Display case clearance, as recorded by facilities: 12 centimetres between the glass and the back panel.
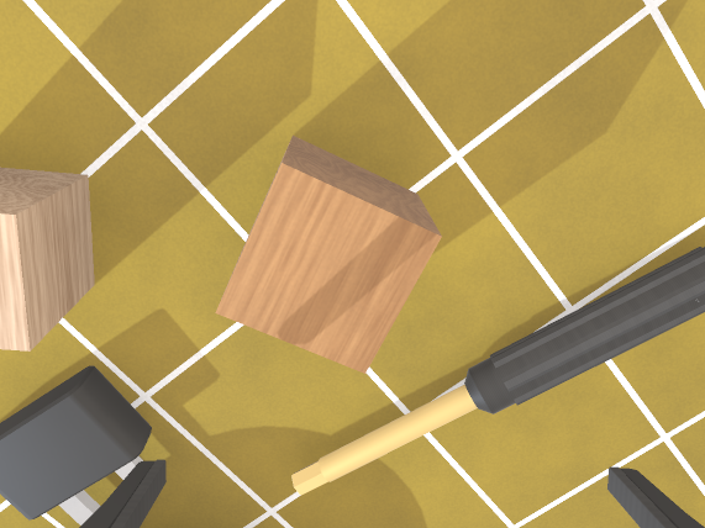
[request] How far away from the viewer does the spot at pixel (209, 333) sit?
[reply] About 17 centimetres
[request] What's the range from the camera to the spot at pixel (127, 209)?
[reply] About 15 centimetres
